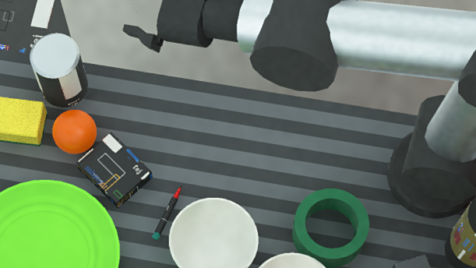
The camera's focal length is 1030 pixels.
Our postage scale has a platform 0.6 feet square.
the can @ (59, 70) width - 0.2 feet
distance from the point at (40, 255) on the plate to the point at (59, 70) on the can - 0.9 feet
